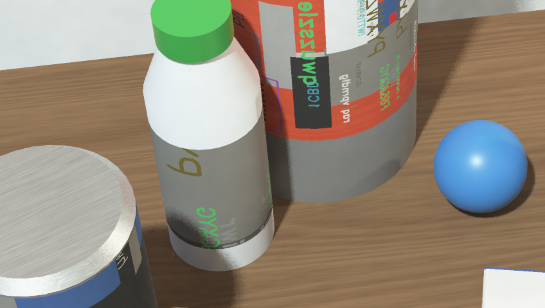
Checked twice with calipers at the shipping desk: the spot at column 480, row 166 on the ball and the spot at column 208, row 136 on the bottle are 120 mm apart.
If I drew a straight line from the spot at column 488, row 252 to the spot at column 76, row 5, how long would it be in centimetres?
It comes to 28.4 centimetres.

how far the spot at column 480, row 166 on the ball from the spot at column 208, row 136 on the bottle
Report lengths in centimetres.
Using the given value, 12 centimetres.

